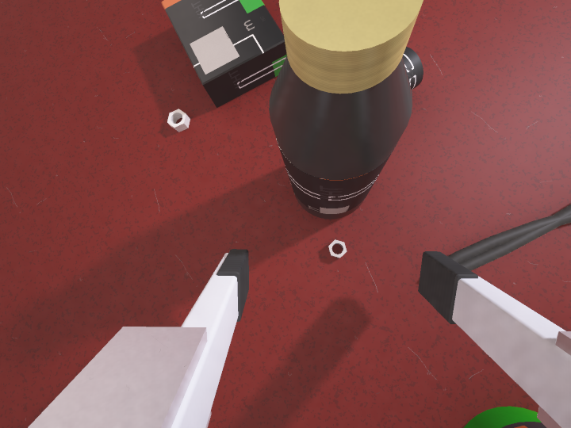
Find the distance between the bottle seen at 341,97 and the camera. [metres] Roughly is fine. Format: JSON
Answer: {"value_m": 0.07}
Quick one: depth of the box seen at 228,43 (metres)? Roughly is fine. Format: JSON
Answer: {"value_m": 0.18}
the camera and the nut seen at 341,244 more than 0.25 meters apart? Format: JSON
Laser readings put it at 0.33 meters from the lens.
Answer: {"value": true}
